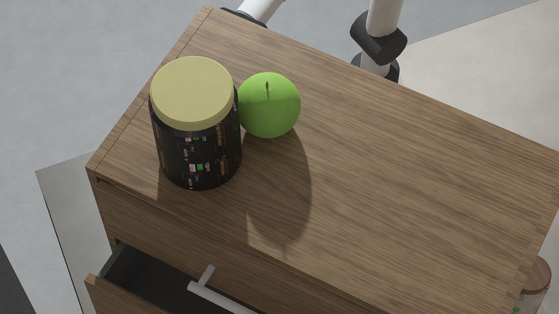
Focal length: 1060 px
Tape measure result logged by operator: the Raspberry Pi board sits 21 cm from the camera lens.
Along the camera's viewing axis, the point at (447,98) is 194 cm out.
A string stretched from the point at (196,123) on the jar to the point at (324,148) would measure 19 cm.
